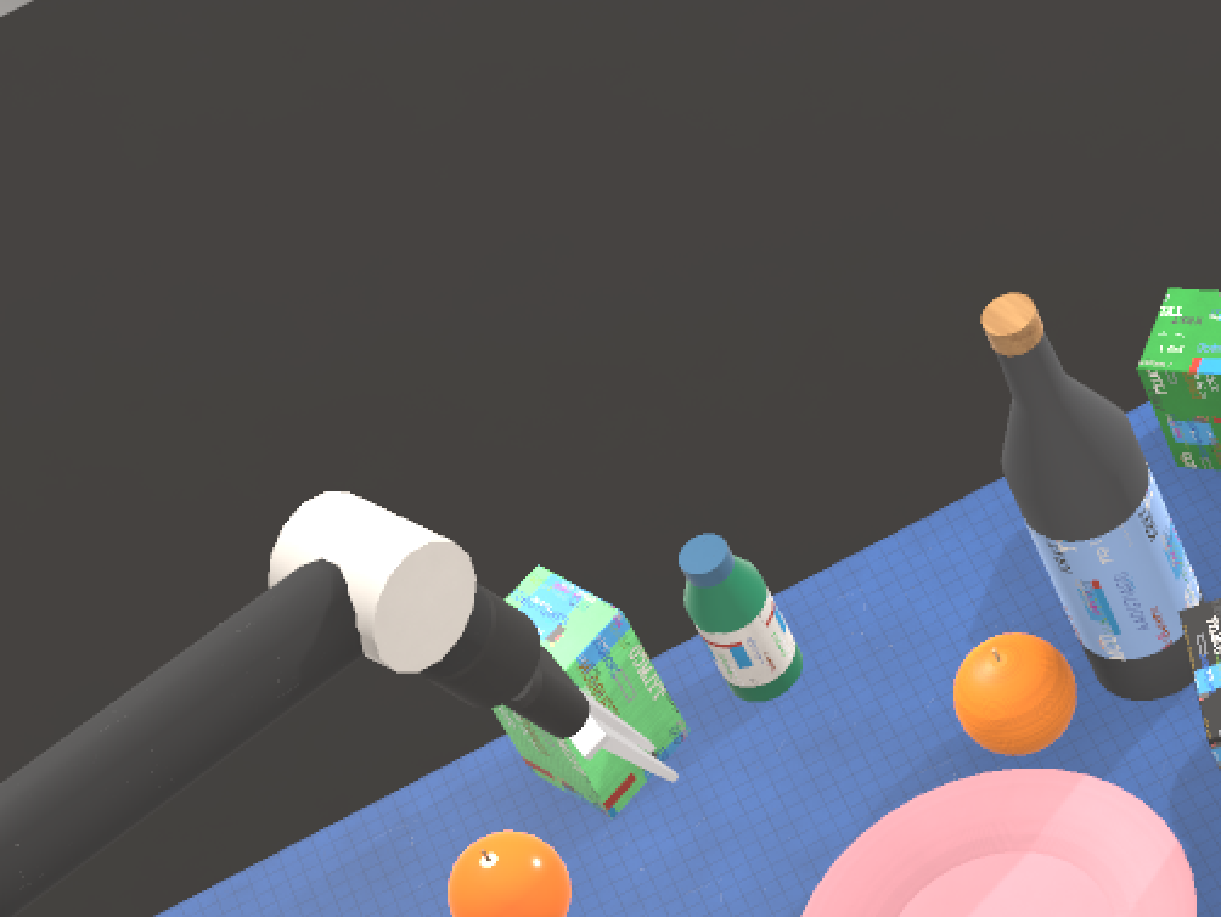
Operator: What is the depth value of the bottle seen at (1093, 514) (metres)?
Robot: 2.79 m
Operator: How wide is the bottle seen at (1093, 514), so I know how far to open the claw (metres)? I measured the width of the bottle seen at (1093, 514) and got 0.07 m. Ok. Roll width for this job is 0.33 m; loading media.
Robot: 0.07 m
